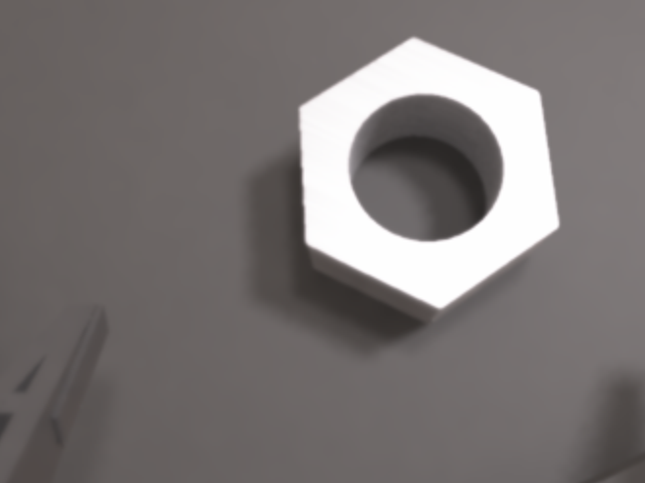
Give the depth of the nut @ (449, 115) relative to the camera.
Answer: 140 mm
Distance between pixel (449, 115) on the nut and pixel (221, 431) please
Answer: 65 mm
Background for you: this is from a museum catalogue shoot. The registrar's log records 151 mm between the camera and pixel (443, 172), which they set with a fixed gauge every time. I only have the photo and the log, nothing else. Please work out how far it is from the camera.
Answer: 151 mm
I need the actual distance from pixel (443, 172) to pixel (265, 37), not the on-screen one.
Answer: 43 mm
